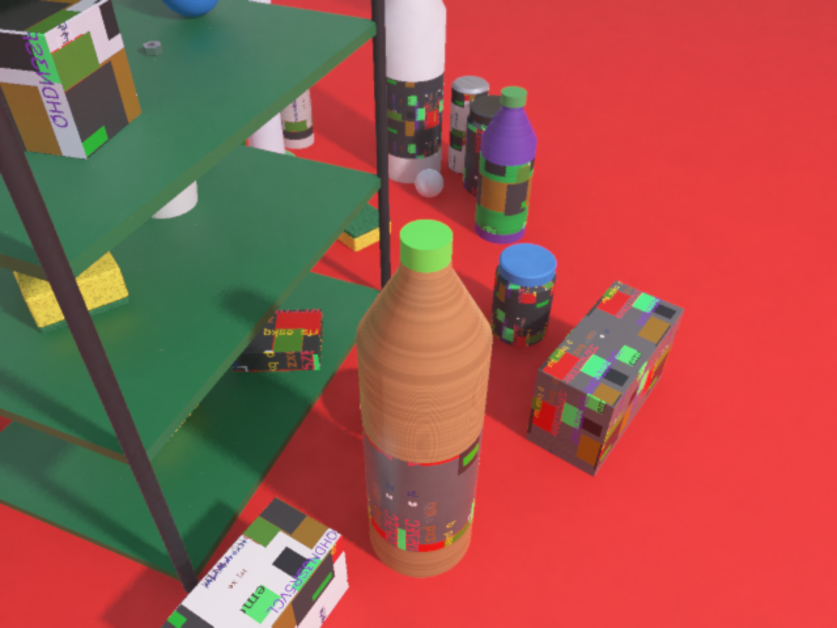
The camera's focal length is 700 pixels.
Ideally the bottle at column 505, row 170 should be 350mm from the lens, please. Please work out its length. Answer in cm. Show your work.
Depth ≈ 86.5 cm
Opposite edges: (499, 242), (514, 87)
Size in the image = sqrt((514 - 499)^2 + (242 - 87)^2) = 156 px
True size = depth * size in the image / focal length = 86.5 * 156 / 700 = 19.3 cm
